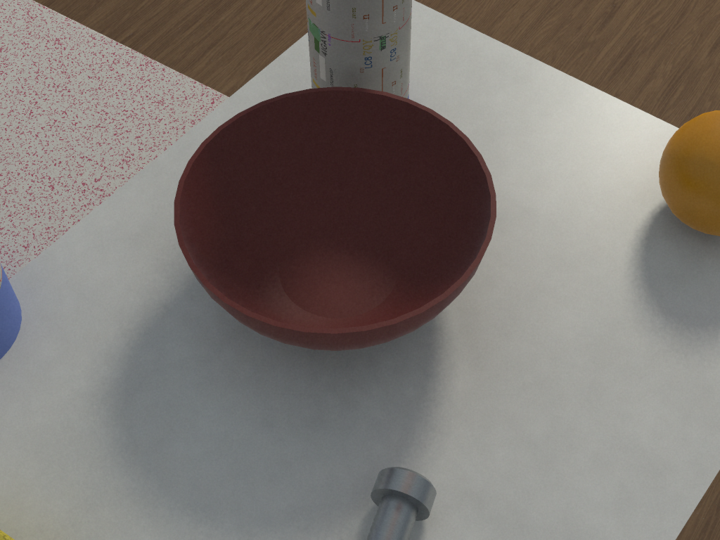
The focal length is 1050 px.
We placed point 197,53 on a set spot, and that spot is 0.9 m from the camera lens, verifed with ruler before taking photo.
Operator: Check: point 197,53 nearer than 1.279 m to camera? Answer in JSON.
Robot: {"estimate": true}
